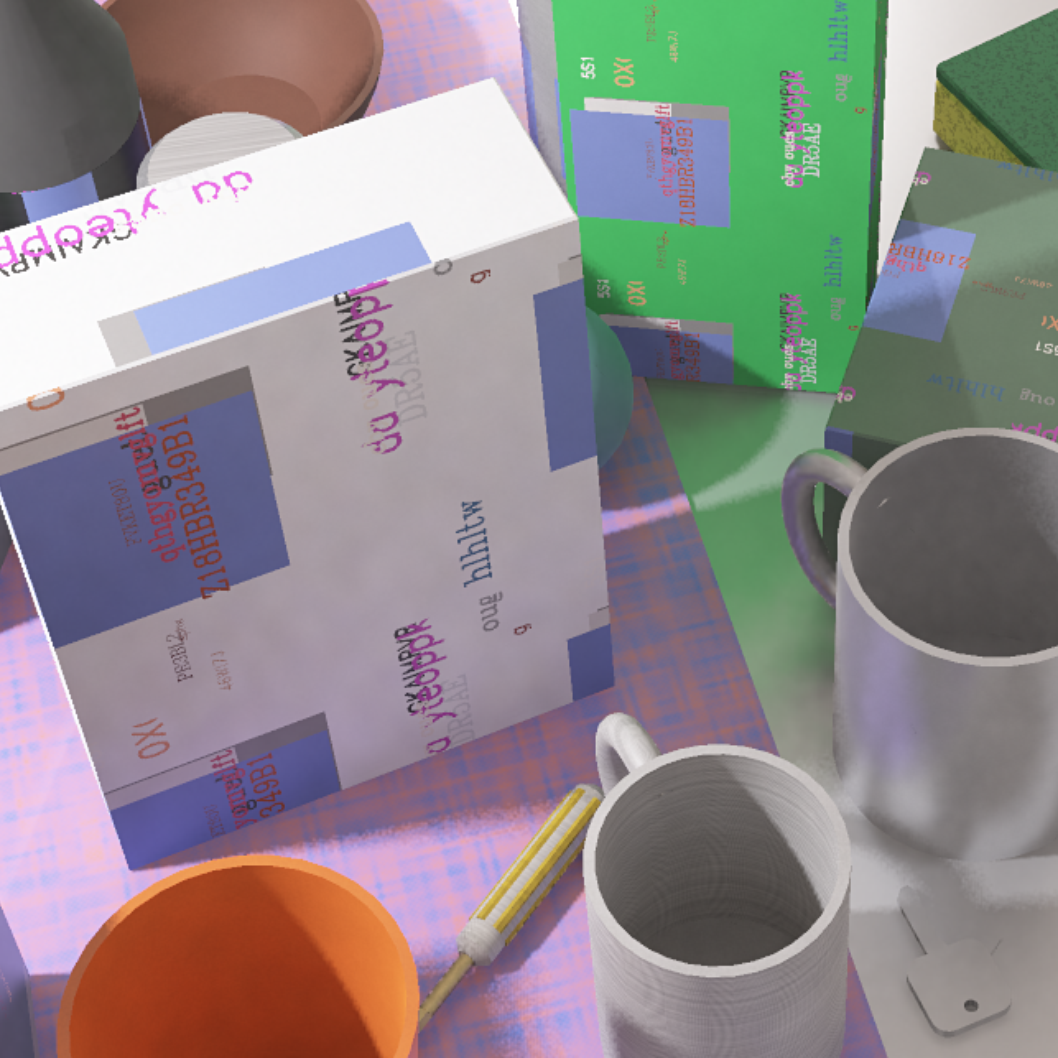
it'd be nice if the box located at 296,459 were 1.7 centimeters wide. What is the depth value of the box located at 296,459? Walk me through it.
Actual span ~ 15.5 cm
Opposite edges: (21, 565), (590, 371)
Apparent span = sqrt((590 - 21)**2 + (565 - 371)**2) = 601 px
Focal length ~ 2770 px
Depth = focal length * actual span / apparent span = 2770 * 15.5 / 601 = 71.4 cm
